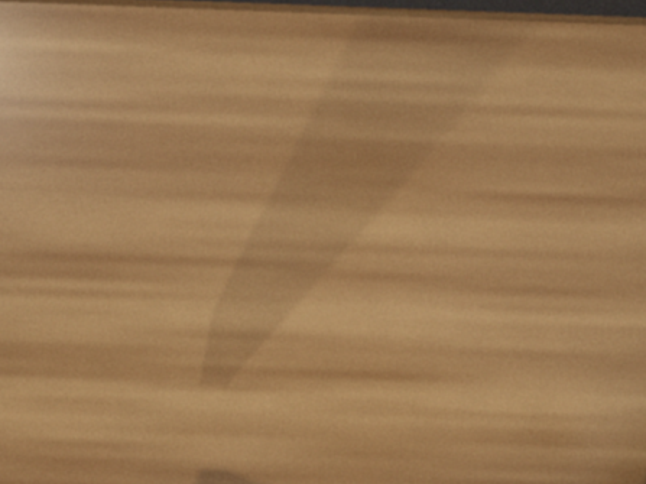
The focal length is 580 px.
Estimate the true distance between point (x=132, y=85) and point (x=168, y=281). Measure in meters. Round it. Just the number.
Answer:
0.04
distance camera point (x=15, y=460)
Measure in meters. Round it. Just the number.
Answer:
0.12
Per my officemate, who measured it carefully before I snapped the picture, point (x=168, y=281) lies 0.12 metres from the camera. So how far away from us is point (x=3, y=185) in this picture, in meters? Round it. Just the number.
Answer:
0.12
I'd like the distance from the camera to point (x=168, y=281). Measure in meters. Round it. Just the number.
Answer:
0.12
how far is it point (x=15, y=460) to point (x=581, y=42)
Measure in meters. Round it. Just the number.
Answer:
0.14
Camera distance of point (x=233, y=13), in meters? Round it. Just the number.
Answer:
0.11
